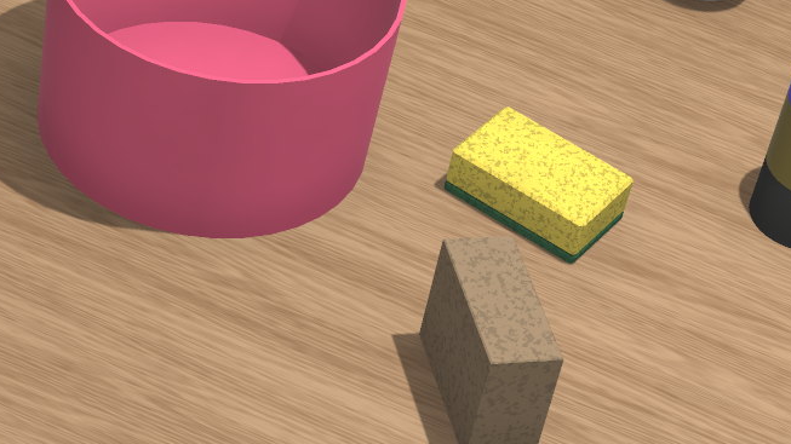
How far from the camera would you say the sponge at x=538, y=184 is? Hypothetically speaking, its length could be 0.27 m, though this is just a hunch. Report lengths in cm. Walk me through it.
Real span ≈ 9.8 cm
Edge pixels: (465, 140), (611, 227)
Span in the image = √((611 - 465)² + (227 - 140)²) = 170 px
Focal length ≈ 2610 px
Depth = focal length · real span / span in the image = 2610 · 9.8 / 170 = 150.5 cm
